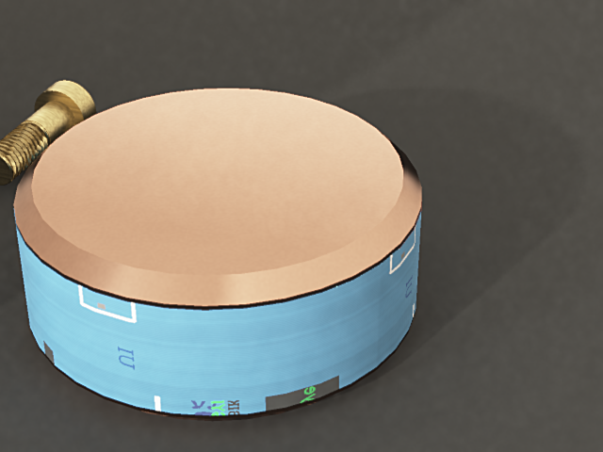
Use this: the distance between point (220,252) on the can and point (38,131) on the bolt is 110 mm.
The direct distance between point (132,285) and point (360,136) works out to 70 mm.
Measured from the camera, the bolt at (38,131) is 337 mm away.
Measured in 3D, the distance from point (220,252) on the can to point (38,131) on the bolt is 110 mm.
